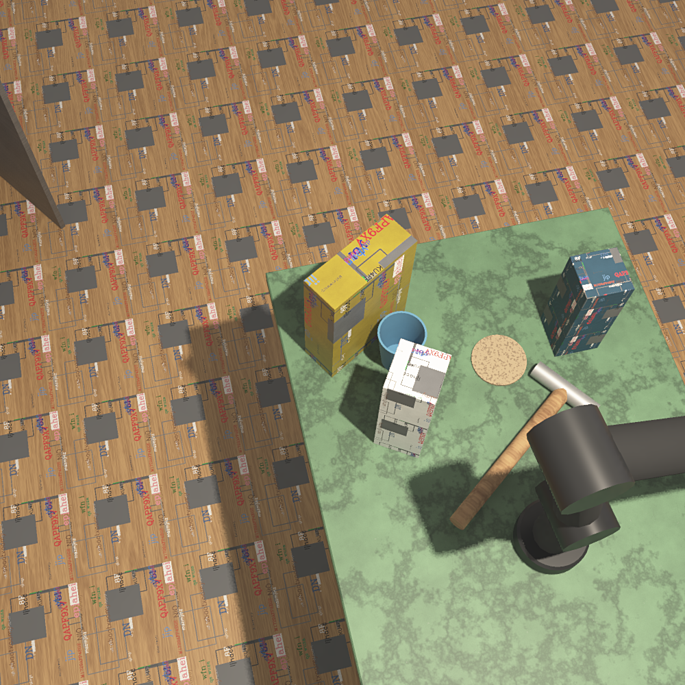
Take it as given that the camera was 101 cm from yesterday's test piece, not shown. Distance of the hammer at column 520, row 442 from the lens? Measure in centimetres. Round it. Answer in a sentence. Measured from the camera, the hammer at column 520, row 442 is 134 cm away.
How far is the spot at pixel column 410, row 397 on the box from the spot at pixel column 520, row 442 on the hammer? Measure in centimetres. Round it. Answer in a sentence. In the real scene, the spot at pixel column 410, row 397 on the box and the spot at pixel column 520, row 442 on the hammer are separated by 26 cm, point to point.
